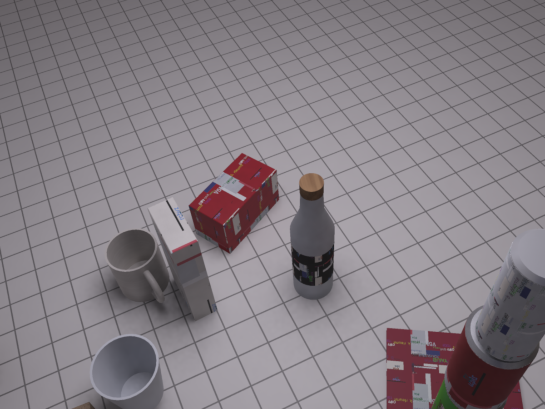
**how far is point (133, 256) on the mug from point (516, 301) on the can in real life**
61 cm

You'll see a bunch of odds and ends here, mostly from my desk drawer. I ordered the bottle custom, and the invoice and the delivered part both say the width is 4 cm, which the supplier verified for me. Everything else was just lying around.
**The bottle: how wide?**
4 cm

